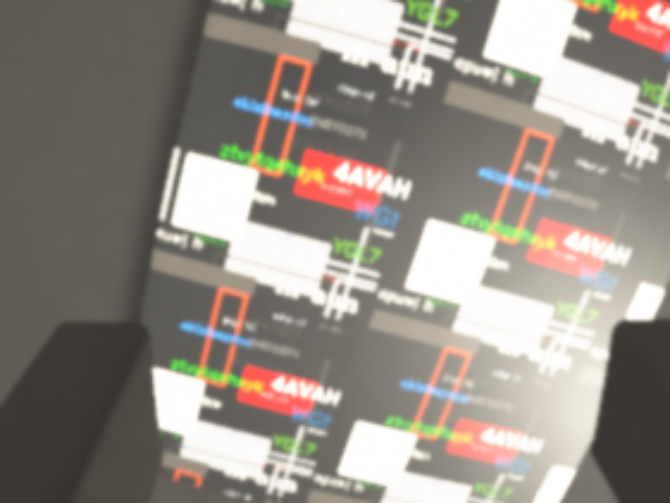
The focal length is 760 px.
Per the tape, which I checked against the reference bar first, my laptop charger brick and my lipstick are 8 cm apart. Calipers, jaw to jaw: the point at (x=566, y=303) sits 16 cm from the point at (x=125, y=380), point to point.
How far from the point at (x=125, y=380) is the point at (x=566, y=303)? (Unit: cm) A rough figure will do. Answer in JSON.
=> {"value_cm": 16}
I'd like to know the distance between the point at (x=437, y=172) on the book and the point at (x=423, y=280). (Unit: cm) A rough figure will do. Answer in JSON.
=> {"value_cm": 3}
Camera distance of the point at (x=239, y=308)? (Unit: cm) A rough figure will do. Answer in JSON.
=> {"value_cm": 22}
